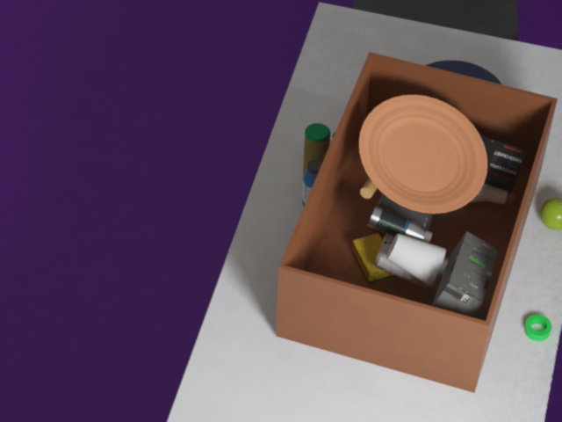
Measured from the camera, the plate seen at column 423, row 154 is 3.12 meters away.
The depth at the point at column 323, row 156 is 3.23 meters.
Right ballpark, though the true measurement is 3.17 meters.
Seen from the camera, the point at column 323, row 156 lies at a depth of 3.17 meters.
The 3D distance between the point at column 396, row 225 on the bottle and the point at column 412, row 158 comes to 0.16 meters.
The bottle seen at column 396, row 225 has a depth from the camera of 2.97 meters.
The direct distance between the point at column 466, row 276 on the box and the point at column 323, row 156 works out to 0.47 meters.
